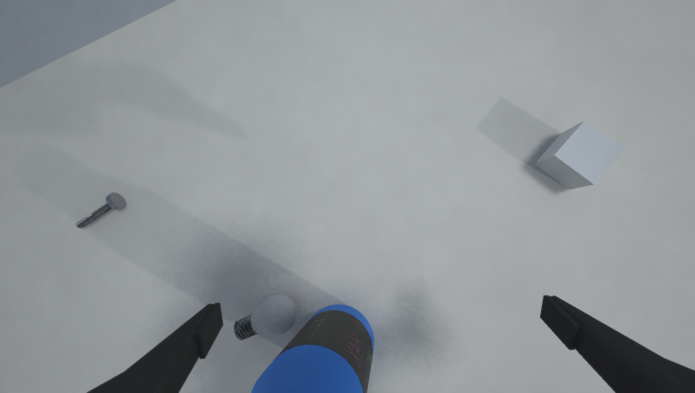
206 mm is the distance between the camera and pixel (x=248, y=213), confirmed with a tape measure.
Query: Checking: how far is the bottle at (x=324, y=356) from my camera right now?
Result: 118 mm.
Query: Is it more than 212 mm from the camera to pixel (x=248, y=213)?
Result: No.
